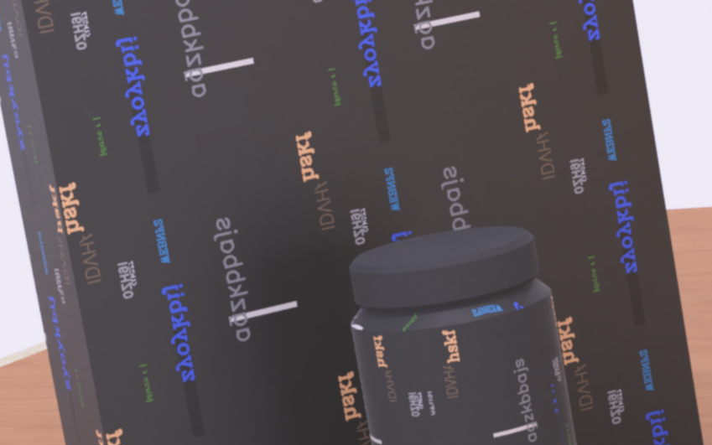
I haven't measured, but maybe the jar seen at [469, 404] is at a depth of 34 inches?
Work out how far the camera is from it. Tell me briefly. About 36.1 inches from the camera.
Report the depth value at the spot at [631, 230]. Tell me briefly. Around 41.3 inches.
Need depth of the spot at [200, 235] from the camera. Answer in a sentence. The depth is 39 inches.
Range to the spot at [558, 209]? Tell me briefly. 40.9 inches.
